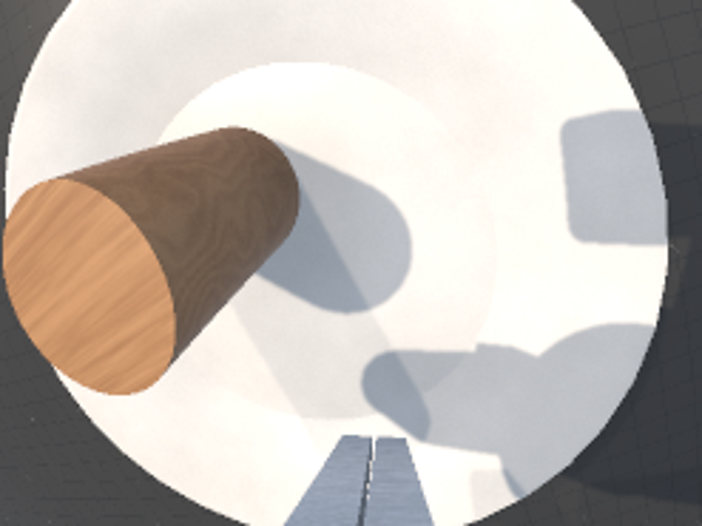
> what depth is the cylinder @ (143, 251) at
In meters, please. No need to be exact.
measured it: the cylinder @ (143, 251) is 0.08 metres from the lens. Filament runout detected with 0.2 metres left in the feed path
0.08 metres
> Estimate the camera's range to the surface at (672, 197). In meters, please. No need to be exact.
approx. 0.14 metres
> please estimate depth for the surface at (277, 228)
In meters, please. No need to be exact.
approx. 0.14 metres
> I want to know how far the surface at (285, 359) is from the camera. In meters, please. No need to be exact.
approx. 0.18 metres
